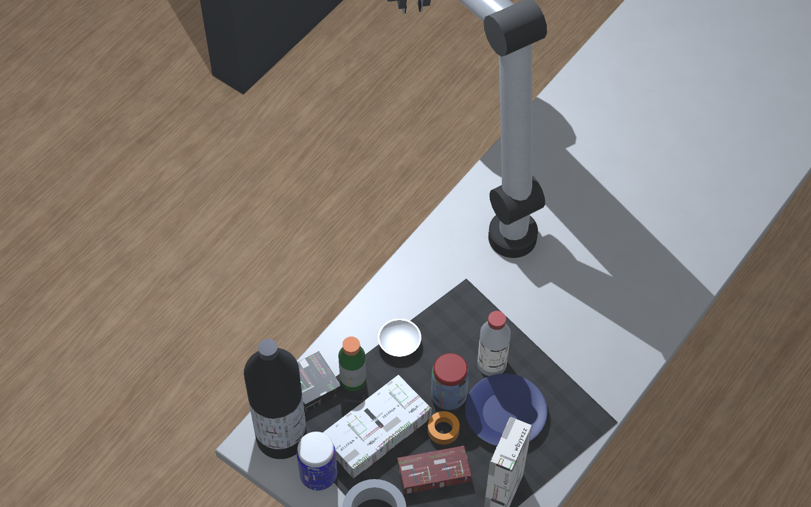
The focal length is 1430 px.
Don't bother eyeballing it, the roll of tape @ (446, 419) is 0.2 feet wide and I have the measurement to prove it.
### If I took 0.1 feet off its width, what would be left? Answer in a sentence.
That would be 0.1 feet.

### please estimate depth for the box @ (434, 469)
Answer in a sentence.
The box @ (434, 469) is at a depth of 9 feet.

